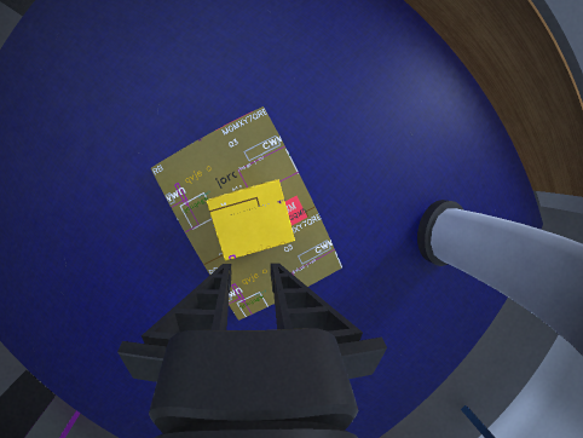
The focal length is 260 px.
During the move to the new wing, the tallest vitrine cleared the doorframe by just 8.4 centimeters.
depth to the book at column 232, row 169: 25.1 centimeters
